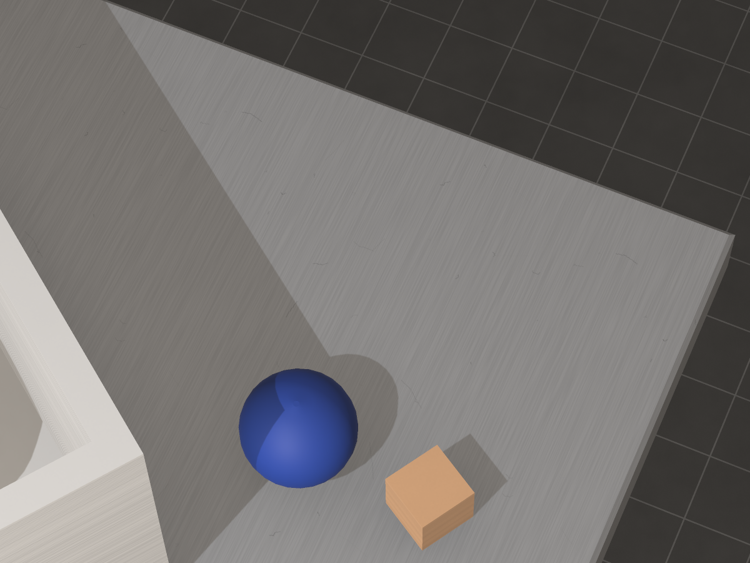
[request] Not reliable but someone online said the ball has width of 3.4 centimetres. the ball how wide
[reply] 4.2 centimetres.
